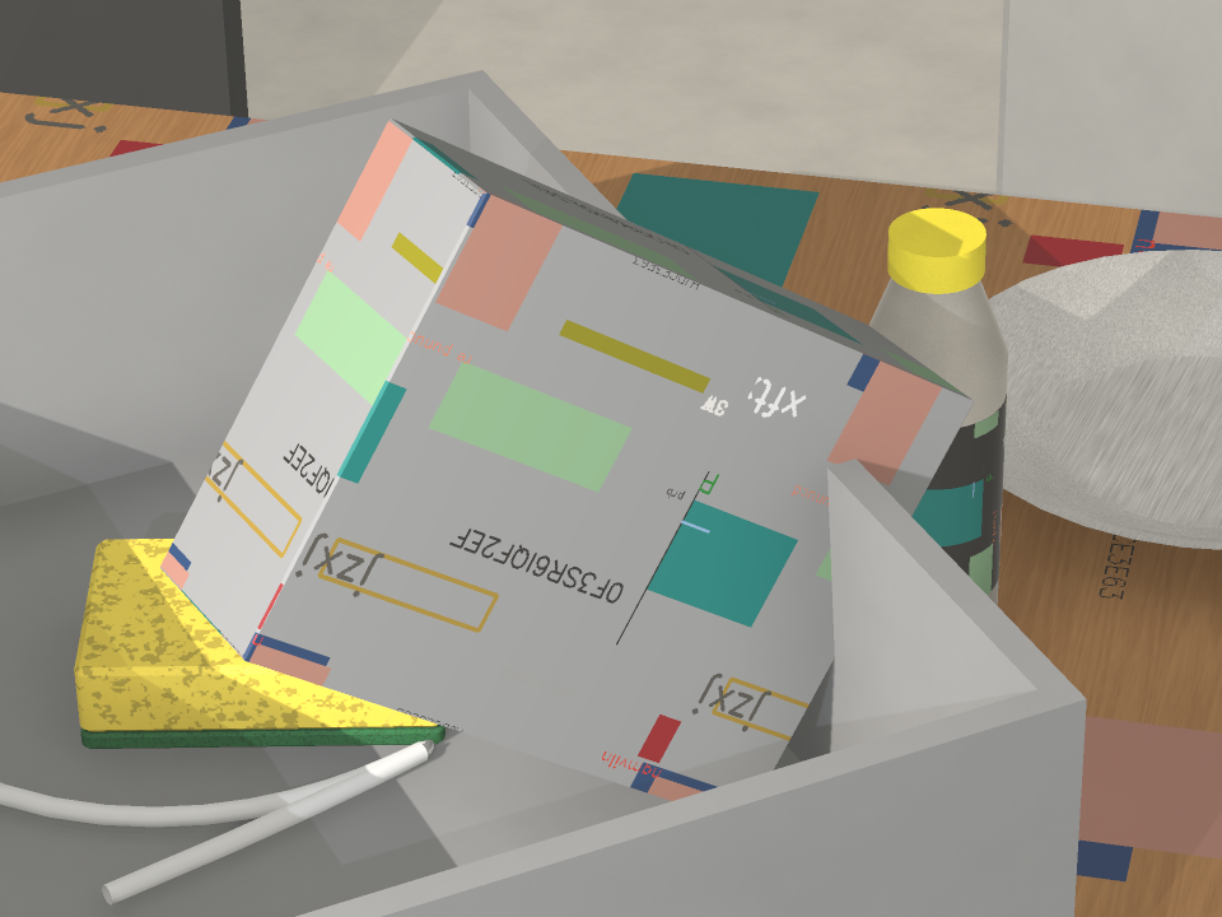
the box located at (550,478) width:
191 millimeters.
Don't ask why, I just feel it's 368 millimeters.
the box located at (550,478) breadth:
191 millimeters.
